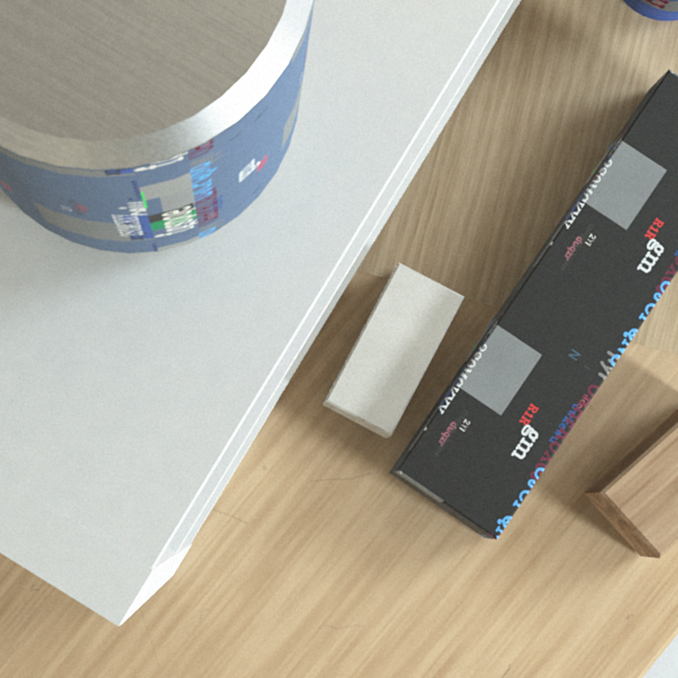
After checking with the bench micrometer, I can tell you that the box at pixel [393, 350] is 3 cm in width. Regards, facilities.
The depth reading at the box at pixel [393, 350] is 76 cm.
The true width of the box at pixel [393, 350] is 3 cm.
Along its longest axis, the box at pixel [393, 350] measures 7 cm.
